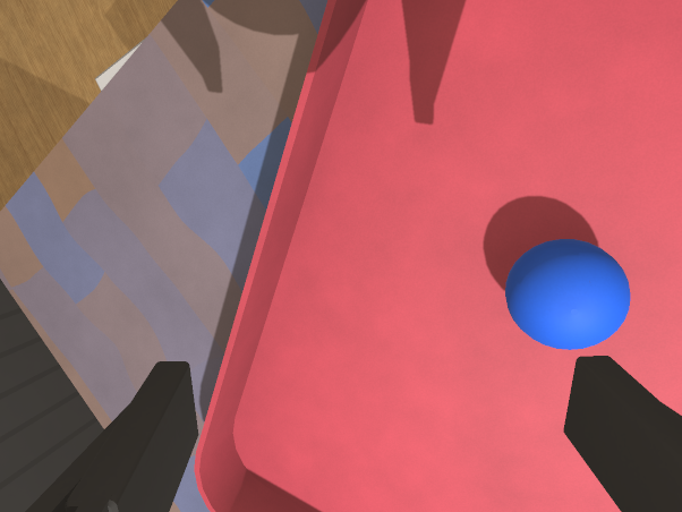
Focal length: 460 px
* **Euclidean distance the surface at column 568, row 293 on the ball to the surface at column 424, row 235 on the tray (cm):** 7
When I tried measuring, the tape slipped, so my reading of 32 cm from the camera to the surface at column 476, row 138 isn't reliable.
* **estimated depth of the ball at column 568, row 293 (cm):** 16
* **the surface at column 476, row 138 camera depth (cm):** 20
